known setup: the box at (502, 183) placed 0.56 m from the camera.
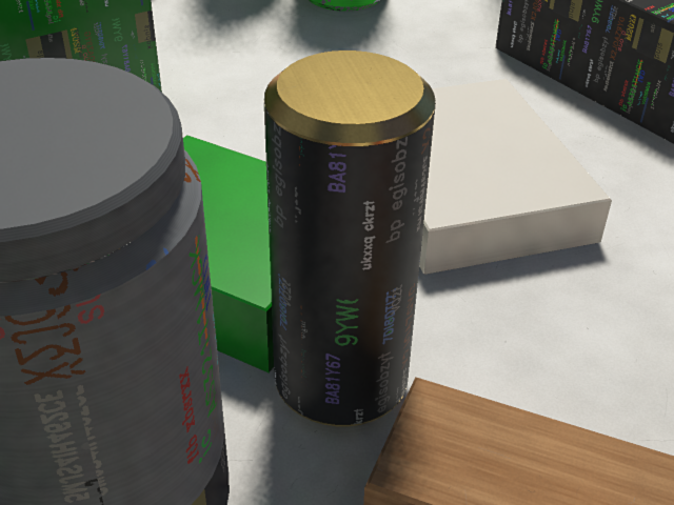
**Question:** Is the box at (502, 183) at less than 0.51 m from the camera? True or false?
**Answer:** False.

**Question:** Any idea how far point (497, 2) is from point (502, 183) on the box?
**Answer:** 0.34 m.

